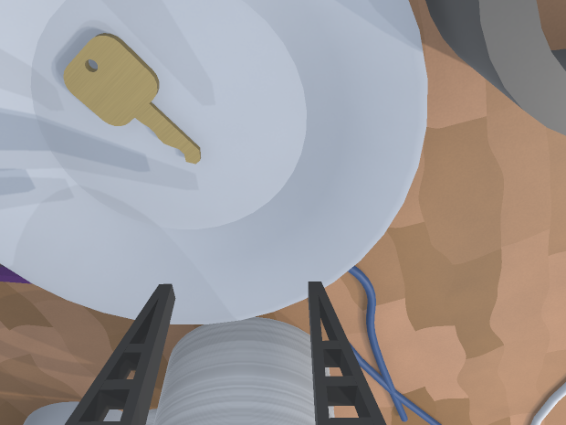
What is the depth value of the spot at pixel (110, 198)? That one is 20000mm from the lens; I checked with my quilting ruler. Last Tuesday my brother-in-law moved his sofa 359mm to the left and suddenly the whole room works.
It looks closer to 175mm, so I'd double-check that 20000mm.
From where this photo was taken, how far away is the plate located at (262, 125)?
158mm
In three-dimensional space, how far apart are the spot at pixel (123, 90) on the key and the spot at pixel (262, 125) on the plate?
48mm
